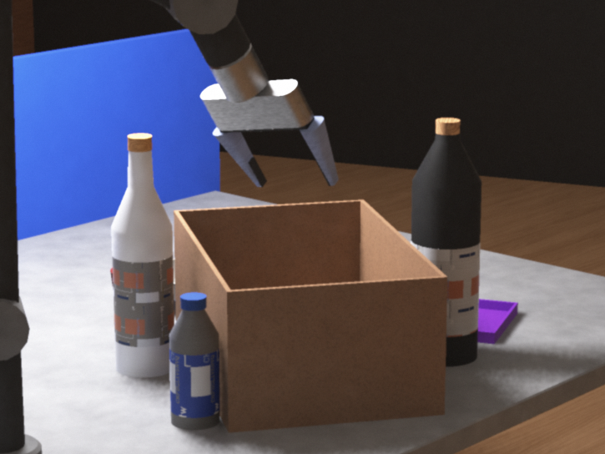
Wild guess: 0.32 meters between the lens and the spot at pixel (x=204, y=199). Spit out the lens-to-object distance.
approx. 3.18 meters
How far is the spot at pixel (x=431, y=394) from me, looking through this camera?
approx. 2.15 meters
